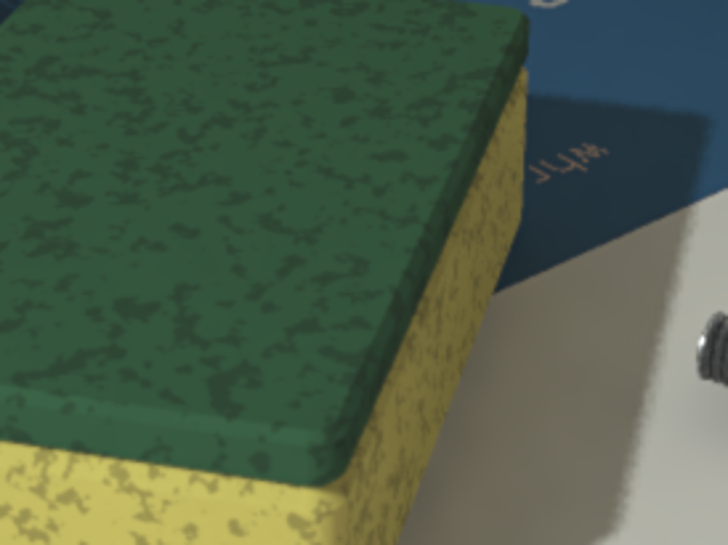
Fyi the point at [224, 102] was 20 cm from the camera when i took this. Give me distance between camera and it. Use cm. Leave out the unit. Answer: 20
